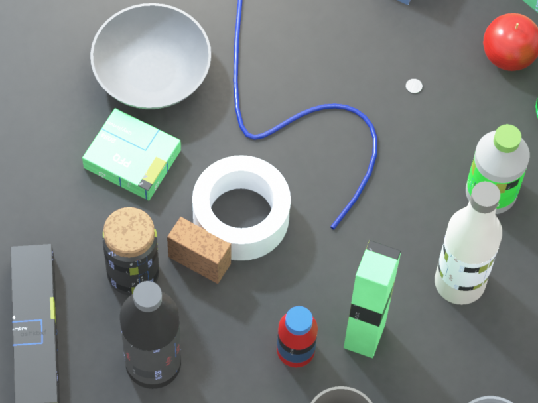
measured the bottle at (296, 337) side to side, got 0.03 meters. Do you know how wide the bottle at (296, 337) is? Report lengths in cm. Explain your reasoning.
Real size ≈ 3.0 cm (given)
Answer: 3.0 cm
